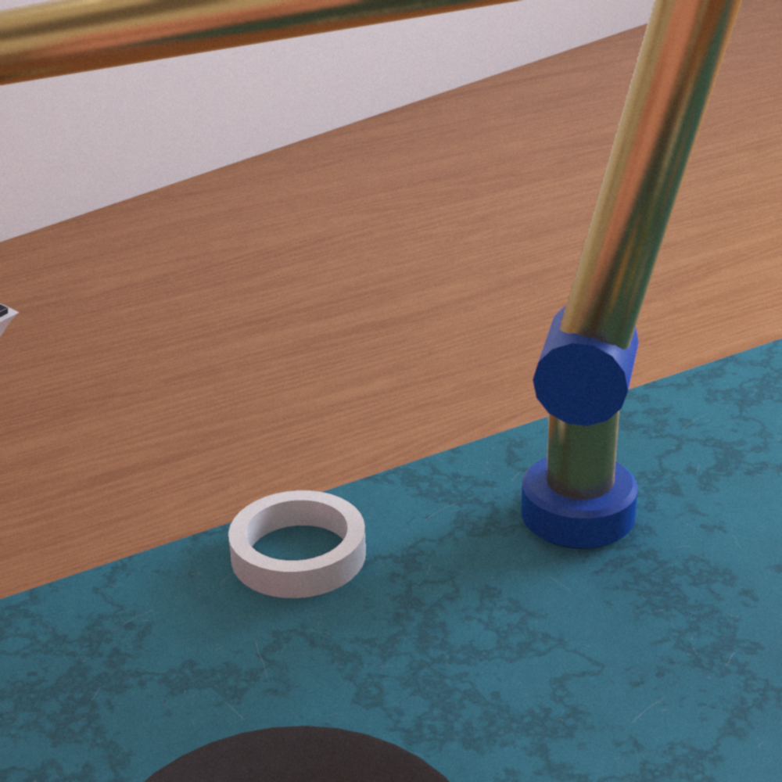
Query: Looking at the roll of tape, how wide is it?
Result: roughly 3.9 inches
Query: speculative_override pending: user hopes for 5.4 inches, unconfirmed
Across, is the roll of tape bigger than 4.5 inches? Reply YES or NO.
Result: NO
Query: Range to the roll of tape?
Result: roughly 38 inches
